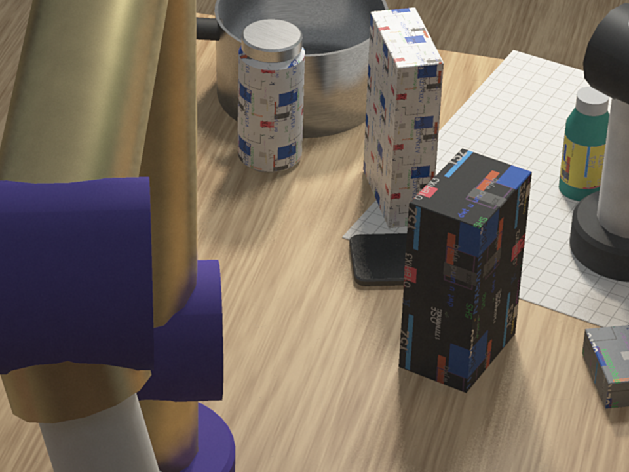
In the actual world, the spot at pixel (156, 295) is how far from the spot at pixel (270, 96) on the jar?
Just about 0.48 meters.
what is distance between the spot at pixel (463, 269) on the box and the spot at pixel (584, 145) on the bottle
Straight line: 0.31 meters.
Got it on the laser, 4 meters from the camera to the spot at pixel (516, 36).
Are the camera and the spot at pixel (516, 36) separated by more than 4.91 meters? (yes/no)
no
